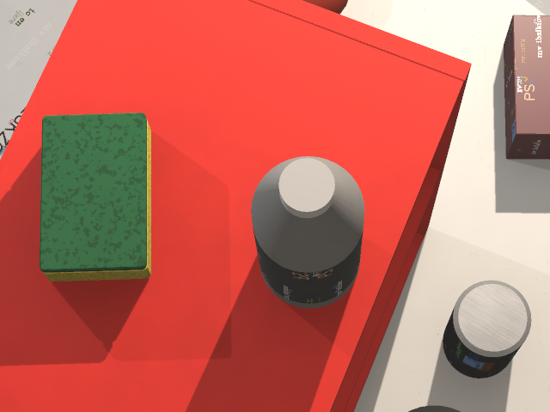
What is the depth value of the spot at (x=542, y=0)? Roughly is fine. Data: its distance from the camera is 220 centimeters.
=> 220 centimeters
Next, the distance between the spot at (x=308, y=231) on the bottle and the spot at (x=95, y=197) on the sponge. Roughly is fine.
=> 18 centimeters
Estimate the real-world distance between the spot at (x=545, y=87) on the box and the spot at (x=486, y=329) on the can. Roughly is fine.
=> 25 centimeters
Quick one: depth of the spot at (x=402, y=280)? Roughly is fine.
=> 140 centimeters
